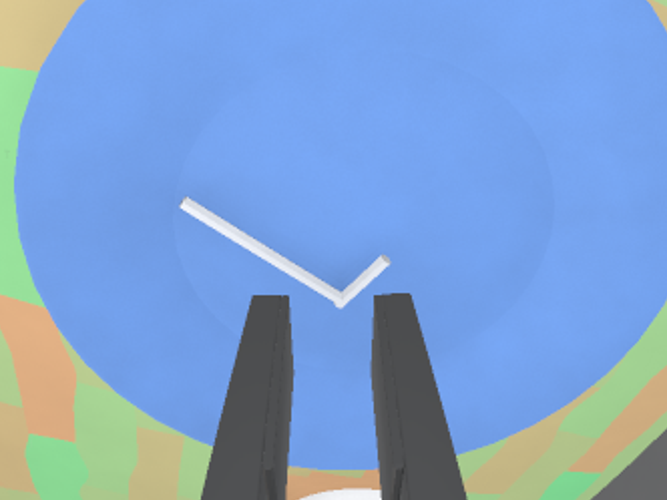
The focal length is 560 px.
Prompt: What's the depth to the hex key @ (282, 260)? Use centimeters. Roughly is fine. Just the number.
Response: 19

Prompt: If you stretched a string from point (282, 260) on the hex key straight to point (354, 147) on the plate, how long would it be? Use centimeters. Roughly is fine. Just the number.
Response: 5

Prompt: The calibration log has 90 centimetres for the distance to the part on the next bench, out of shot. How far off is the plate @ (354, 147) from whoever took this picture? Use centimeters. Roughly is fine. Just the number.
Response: 17

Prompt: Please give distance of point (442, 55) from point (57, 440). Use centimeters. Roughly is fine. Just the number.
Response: 27

